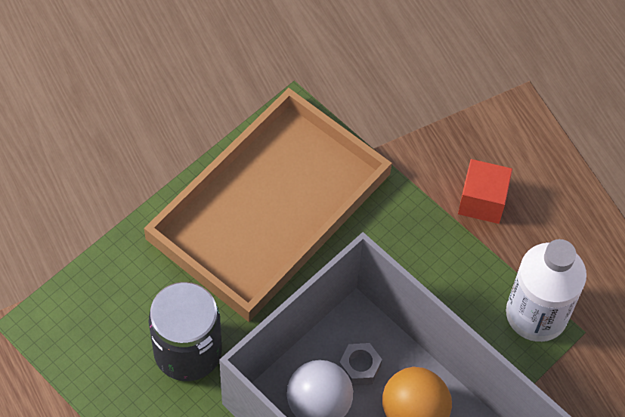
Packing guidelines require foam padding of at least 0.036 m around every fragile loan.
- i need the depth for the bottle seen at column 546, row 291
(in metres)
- About 1.49 m.
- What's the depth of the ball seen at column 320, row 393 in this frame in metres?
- About 1.46 m.
